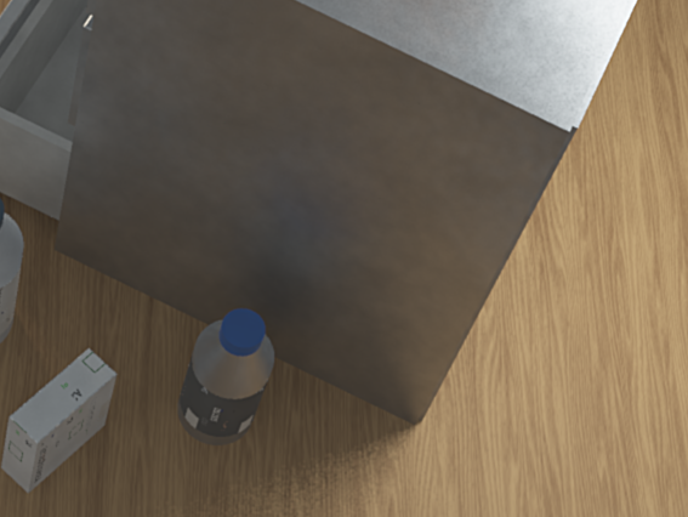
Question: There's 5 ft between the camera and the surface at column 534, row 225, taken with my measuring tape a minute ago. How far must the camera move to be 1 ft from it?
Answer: 4 ft

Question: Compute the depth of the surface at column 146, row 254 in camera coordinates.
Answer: 5 ft

